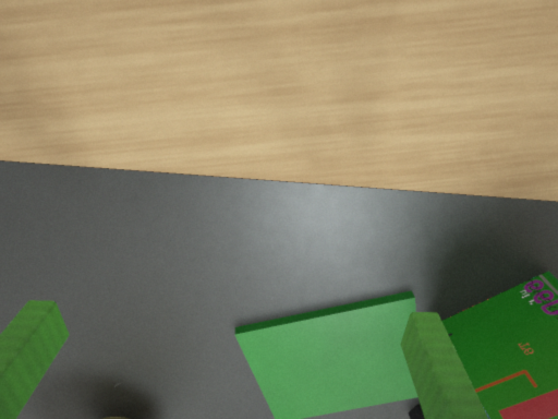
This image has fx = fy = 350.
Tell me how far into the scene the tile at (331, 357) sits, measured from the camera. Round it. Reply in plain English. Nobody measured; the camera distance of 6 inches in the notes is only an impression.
The z-distance from the camera to the tile at (331, 357) is 7 inches.
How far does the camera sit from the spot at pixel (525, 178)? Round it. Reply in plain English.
The distance between the lens and the spot at pixel (525, 178) is 5 inches.
